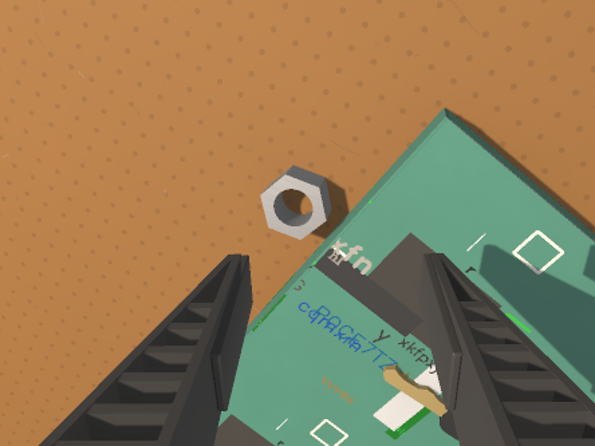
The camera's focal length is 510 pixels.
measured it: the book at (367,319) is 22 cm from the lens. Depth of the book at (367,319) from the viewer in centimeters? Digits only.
22

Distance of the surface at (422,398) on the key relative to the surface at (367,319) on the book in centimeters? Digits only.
4.4

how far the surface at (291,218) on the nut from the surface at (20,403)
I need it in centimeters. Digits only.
21.8

